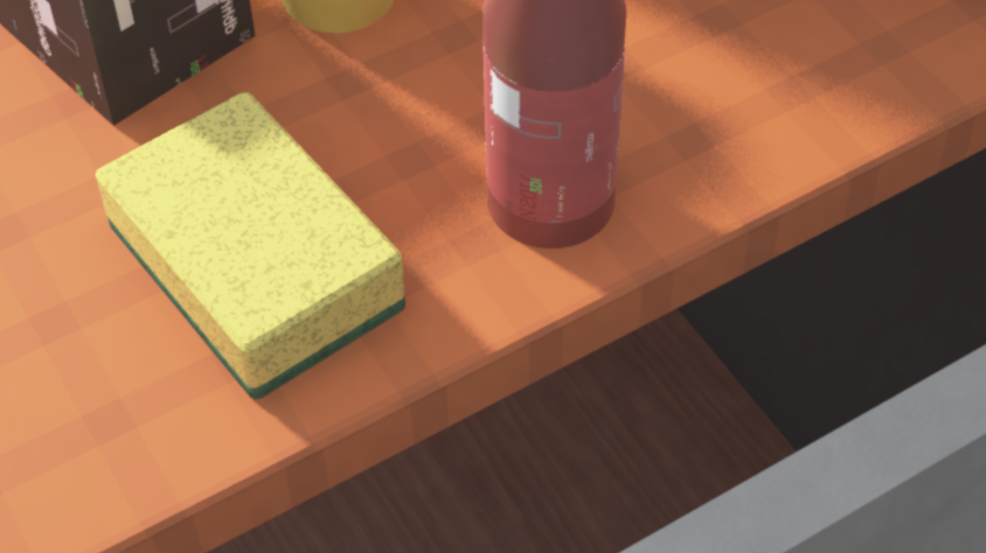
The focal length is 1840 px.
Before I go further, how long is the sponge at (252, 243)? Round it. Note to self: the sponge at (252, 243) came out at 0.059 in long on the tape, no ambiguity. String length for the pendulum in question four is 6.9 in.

0.059 in can't be right. It looks like about 4 in.

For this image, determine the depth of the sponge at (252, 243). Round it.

25 in

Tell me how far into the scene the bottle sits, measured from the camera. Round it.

23 in

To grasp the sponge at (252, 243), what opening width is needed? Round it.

3 in

